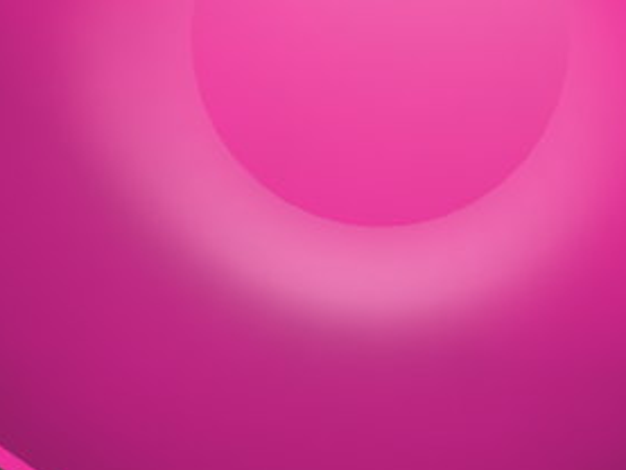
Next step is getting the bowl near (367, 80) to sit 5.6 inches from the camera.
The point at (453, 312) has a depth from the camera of 8.9 inches.
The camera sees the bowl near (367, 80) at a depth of 9 inches.
